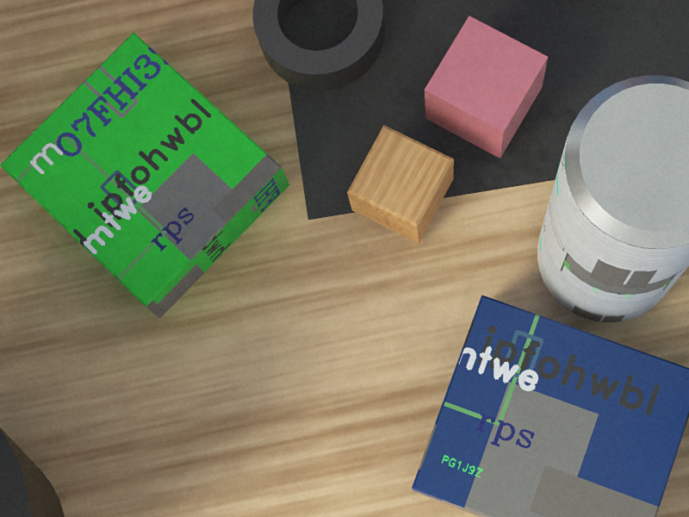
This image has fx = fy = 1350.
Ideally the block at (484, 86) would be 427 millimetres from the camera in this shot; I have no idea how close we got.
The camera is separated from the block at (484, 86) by 505 millimetres.
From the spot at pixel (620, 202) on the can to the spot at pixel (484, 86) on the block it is 127 millimetres.
